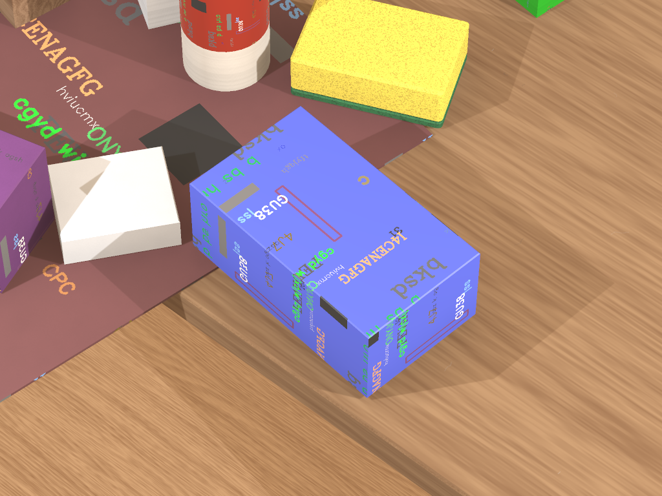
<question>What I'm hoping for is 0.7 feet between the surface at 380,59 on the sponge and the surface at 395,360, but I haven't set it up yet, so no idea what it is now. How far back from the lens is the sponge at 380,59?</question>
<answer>5.7 feet</answer>
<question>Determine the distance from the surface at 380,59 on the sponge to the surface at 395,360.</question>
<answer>0.8 feet</answer>
